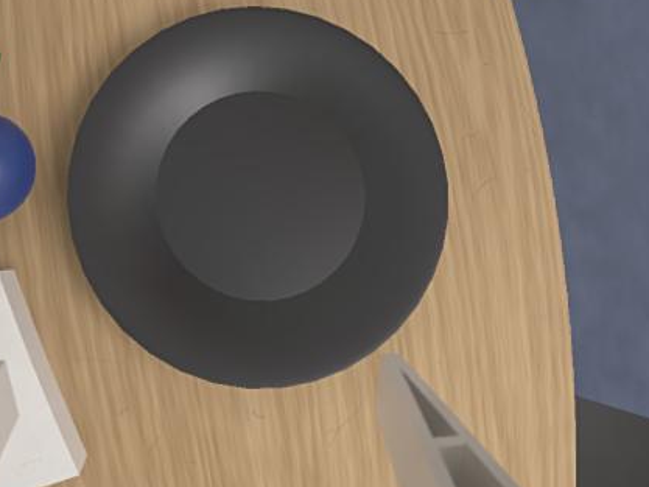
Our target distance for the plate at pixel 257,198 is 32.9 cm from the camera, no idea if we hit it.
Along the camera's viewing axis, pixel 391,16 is 26.6 cm out.
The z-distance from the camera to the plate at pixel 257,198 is 24.2 cm.
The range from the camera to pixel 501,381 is 27.4 cm.
